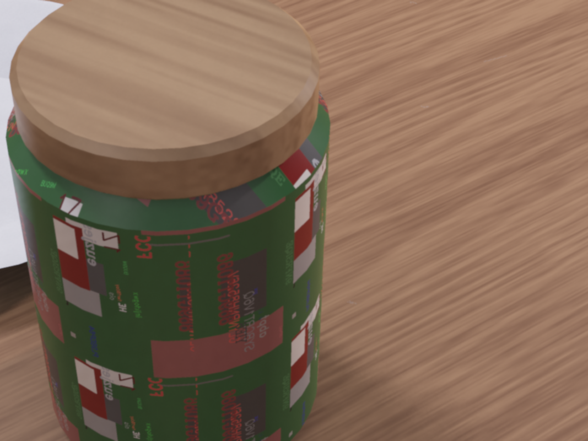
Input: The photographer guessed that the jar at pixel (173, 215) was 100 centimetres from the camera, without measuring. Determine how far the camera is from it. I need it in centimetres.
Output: Somewhere near 28 cm.
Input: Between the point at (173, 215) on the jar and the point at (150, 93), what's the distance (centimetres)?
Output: I get 2.9 cm.
